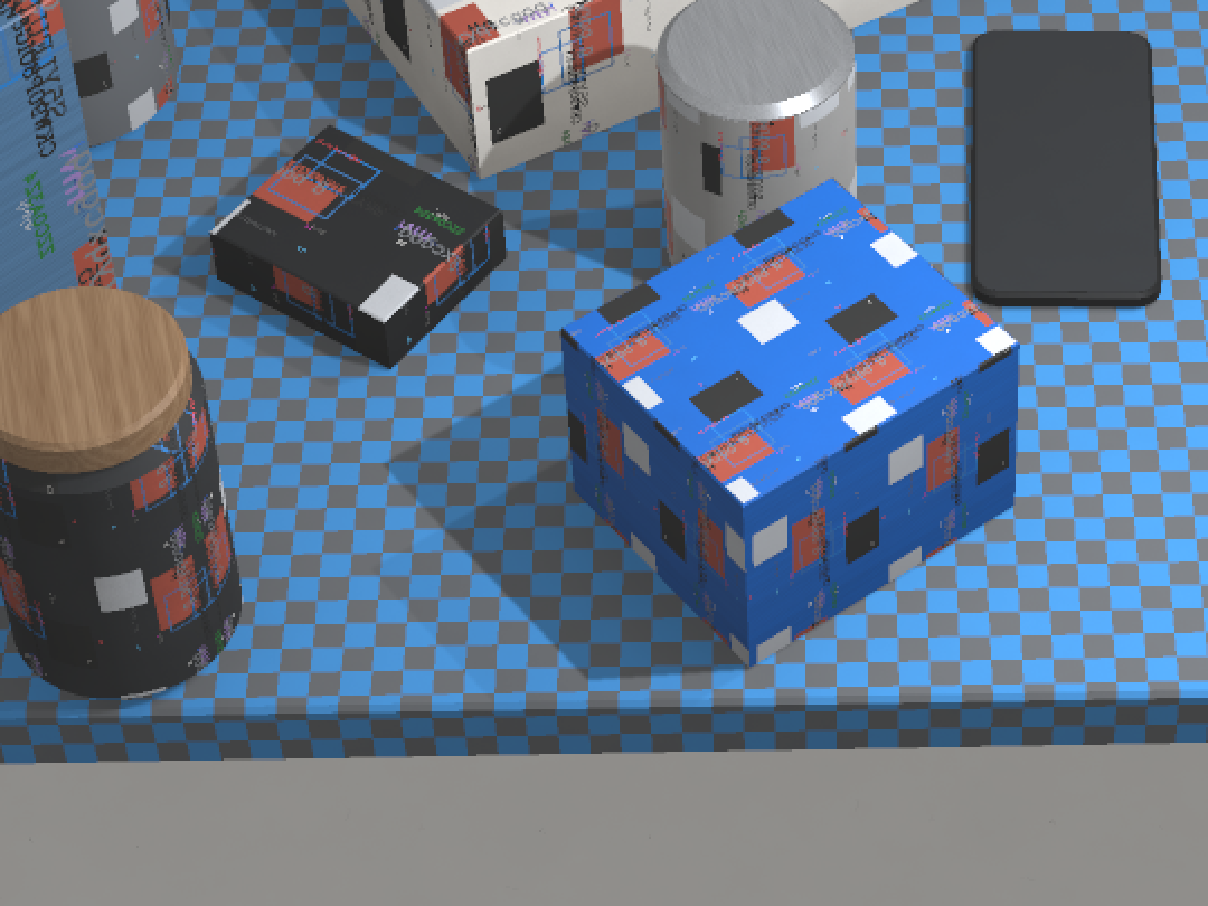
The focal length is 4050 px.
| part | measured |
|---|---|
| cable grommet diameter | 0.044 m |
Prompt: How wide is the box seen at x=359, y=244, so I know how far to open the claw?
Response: Approximately 0.09 m.

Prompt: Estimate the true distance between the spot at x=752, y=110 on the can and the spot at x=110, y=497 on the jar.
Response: Approximately 0.28 m.

